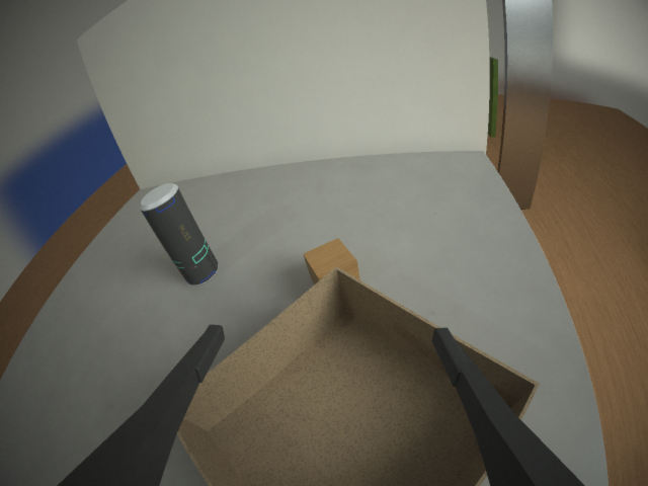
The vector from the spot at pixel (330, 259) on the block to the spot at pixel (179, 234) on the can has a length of 7 inches.
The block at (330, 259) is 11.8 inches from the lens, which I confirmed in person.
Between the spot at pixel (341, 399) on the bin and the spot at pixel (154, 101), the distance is 26.9 inches.
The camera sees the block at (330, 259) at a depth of 11.8 inches.
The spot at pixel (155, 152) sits 25.1 inches from the camera.
